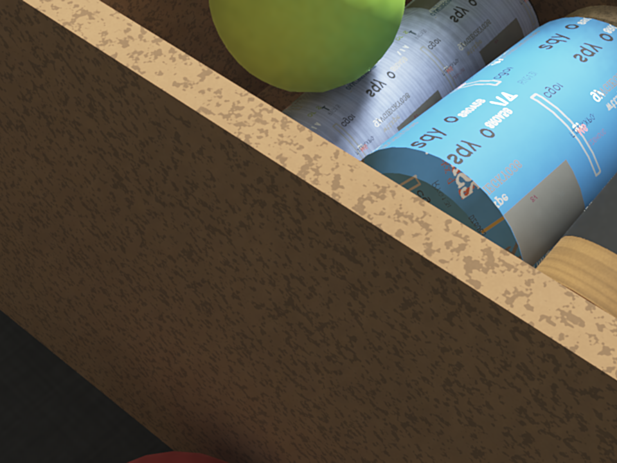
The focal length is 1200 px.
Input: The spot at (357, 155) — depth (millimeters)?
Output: Around 444 mm
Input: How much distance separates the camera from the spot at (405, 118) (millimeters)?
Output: Around 457 mm
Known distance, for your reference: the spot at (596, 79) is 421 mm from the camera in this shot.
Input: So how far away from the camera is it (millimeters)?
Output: 421 mm
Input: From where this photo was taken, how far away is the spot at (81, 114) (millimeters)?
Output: Around 348 mm
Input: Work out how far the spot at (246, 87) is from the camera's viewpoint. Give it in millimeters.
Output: Around 607 mm
